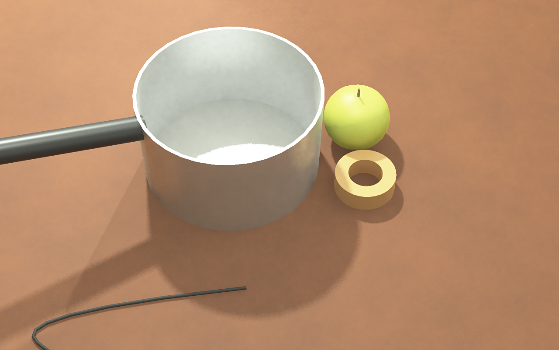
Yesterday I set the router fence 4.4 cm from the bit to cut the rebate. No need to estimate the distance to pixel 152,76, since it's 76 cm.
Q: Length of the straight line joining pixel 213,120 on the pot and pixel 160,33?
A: I get 11.1 cm.
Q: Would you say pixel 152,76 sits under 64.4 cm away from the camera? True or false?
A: false
